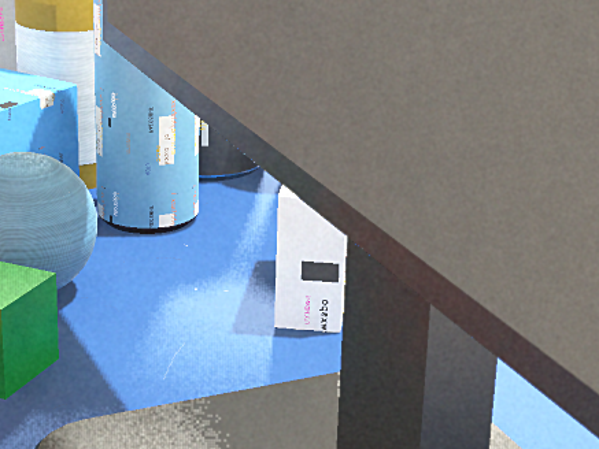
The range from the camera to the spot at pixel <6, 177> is 0.62 meters.
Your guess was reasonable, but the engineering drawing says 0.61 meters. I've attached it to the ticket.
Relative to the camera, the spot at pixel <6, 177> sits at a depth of 0.61 meters.
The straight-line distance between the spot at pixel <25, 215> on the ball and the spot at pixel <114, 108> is 0.11 meters.
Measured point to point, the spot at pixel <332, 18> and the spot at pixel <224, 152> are 0.38 meters apart.
